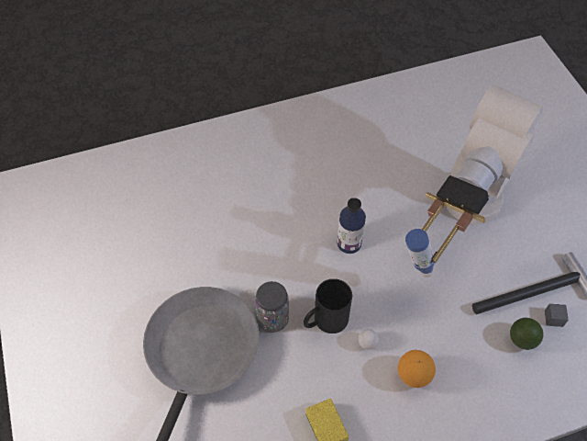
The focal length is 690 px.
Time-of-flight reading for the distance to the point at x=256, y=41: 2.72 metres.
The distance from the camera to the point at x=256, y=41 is 2.72 metres.
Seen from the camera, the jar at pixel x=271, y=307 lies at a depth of 1.32 metres.
